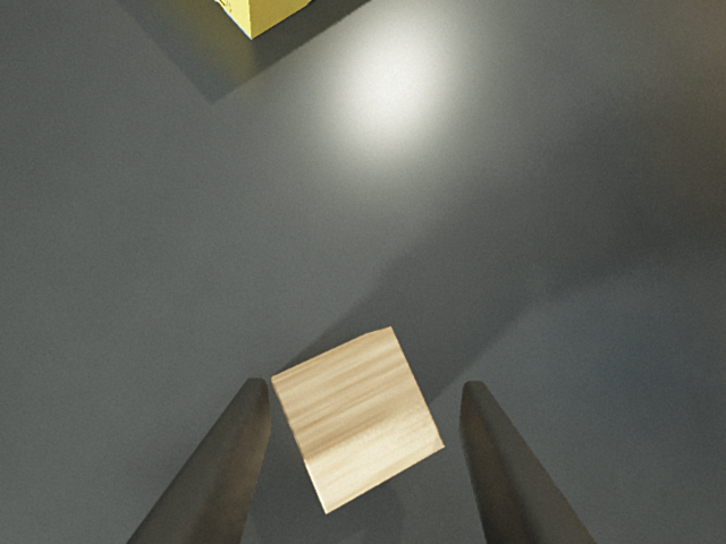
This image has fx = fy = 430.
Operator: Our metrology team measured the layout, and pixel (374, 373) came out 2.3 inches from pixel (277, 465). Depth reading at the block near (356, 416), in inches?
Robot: 4.9
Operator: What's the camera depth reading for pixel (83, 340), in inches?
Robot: 5.9
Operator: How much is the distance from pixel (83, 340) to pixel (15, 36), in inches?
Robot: 4.8
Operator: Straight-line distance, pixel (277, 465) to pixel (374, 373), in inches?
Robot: 2.3
